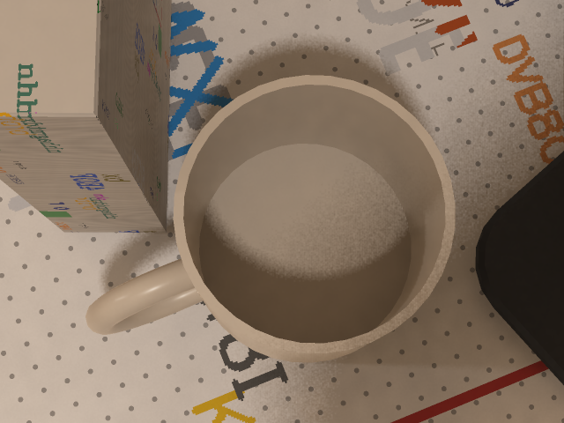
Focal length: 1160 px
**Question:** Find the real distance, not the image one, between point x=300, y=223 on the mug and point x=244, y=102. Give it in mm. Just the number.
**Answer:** 88

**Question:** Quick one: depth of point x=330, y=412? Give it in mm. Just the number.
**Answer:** 419

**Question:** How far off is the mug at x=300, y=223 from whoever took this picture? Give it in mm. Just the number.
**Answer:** 426

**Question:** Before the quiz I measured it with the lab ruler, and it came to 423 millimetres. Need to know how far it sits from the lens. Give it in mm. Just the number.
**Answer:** 423

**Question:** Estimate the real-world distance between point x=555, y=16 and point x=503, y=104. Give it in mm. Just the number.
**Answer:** 40

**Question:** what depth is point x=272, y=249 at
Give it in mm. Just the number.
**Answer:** 421

